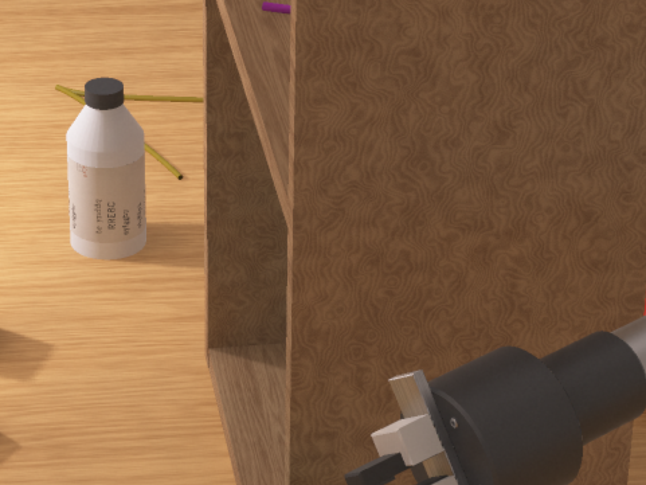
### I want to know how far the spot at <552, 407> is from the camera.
1.174 m

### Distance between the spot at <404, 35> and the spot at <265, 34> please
0.256 m

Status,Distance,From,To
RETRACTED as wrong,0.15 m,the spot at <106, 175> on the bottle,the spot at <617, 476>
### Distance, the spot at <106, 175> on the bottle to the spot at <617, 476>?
0.598 m

